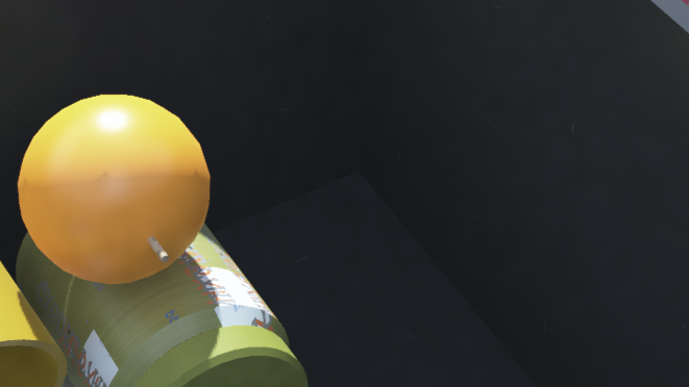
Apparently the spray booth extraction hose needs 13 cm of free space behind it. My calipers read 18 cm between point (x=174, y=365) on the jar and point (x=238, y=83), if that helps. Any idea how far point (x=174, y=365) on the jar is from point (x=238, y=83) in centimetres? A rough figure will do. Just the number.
18

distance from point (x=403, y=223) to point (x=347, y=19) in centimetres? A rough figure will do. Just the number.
10

